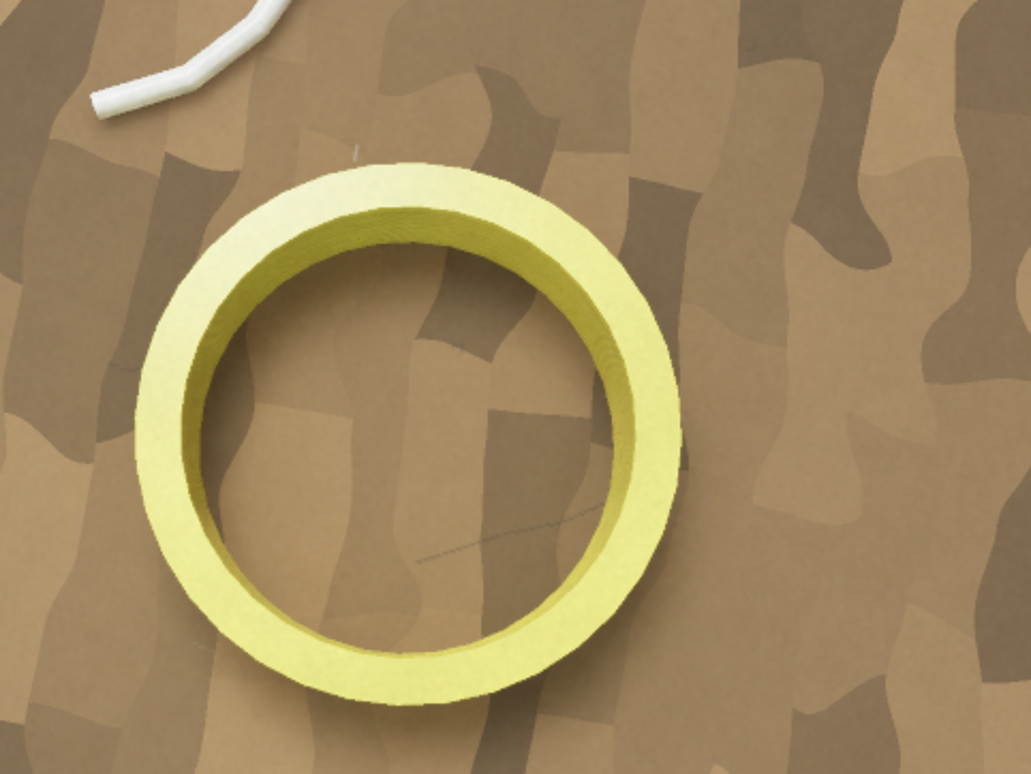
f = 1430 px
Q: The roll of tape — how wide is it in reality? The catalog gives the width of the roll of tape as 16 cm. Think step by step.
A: True size ≈ 16.0 cm (from the question)
So the width is 16.0 cm.
